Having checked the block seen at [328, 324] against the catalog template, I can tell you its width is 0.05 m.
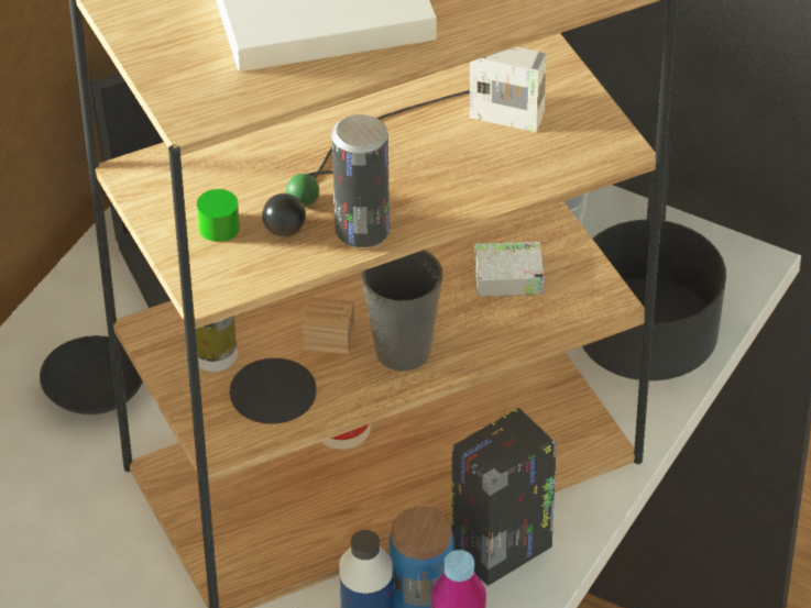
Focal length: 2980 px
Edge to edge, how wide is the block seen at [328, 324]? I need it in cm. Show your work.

True size = 5.0 cm (as stated)
There's nothing to calculate: the width is 5.0 cm.
